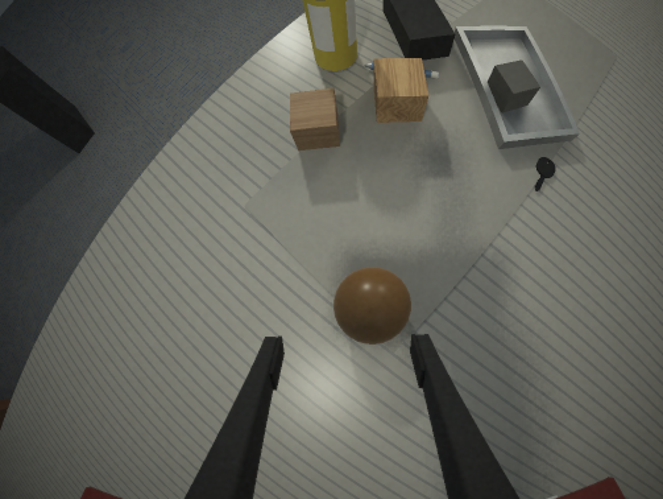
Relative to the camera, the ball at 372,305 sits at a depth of 25.9 cm.
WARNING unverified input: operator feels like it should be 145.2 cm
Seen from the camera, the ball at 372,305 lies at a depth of 25.9 cm.
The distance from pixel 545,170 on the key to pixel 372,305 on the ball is 25.1 cm.
